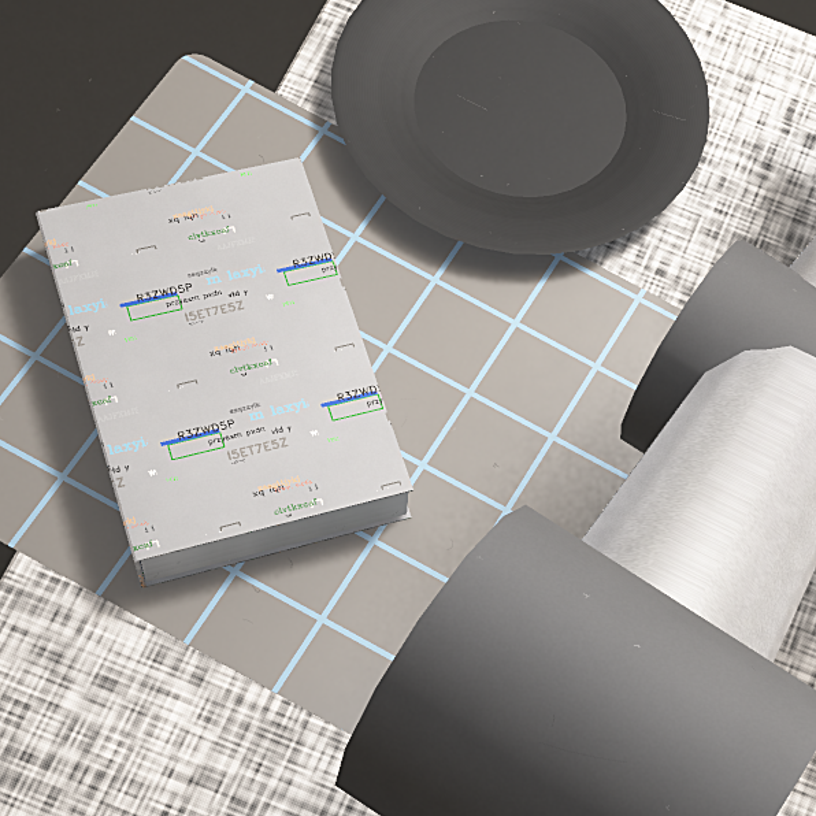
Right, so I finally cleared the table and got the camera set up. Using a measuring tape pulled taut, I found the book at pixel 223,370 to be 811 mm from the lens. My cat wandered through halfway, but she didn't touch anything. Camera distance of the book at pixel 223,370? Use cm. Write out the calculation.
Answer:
Distance ≈ 81.1 cm (as stated)
Answer: 81.1 cm
